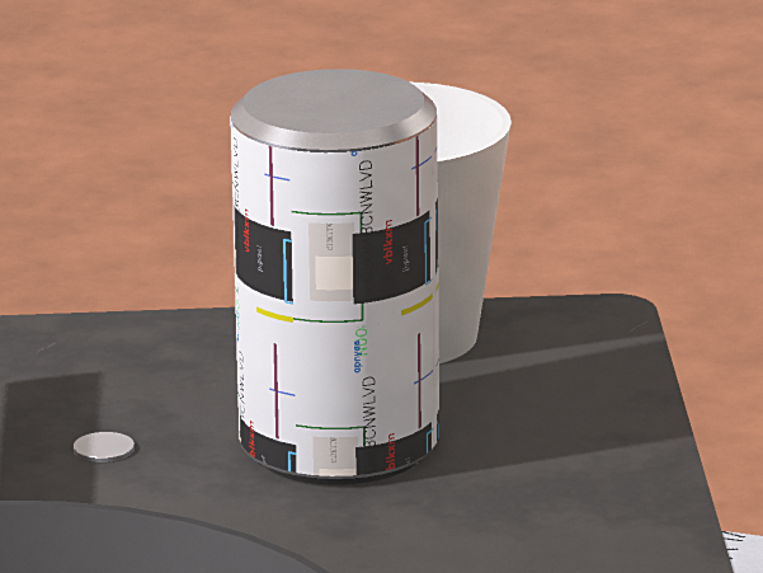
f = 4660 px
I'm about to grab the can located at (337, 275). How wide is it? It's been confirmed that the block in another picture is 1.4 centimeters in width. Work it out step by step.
Distance from the camera ~ 149.8 cm
Opposite edges: (235, 277), (436, 275)
Size in the image = sqrt((436 - 235)**2 + (277 - 275)**2) = 201 px
Physical size = distance from the camera * size in the image / focal length = 149.8 * 201 / 4660 = 6.5 cm
